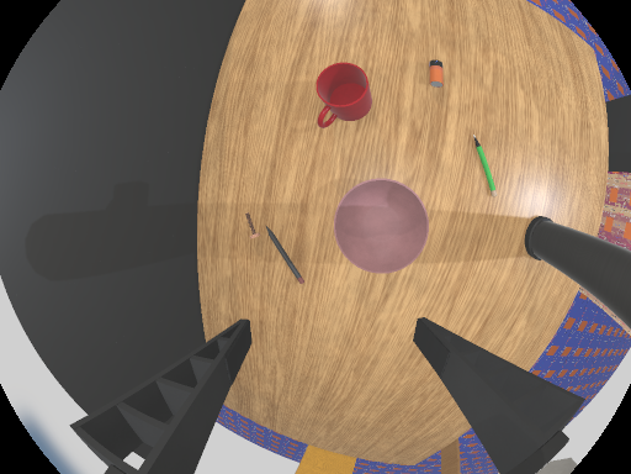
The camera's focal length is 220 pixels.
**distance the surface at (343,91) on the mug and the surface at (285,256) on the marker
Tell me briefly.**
Looks like 14 in.

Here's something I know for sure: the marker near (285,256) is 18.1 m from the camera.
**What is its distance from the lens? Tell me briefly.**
18.1 m can't be right. It looks like about 18.1 in.

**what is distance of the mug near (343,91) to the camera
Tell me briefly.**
The depth is 13.6 in.

